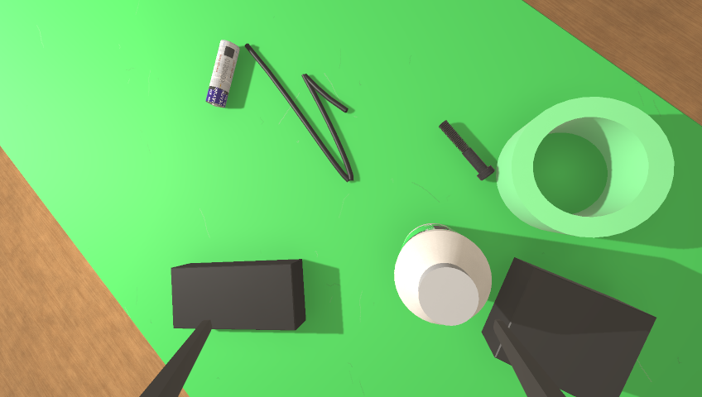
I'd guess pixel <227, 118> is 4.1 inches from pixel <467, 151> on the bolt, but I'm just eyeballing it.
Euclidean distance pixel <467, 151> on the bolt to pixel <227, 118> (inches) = 10.5
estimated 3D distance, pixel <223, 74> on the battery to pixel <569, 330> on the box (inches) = 15.8
